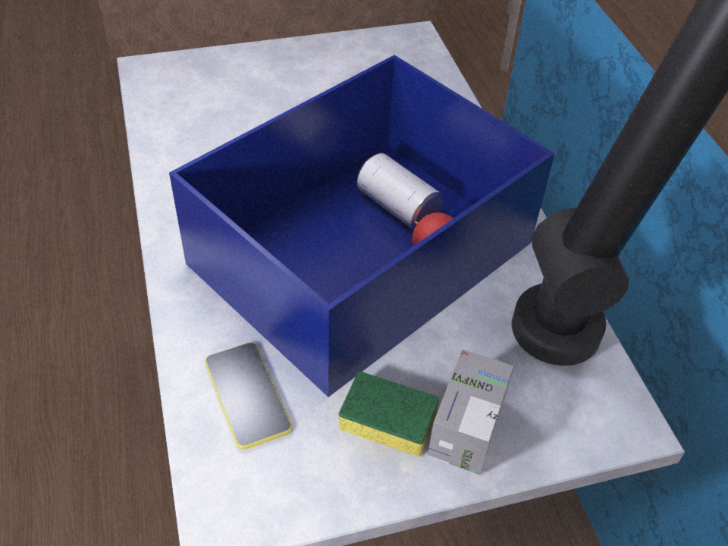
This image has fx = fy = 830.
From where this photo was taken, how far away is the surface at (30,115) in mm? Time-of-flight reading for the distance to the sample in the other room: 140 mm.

about 2662 mm

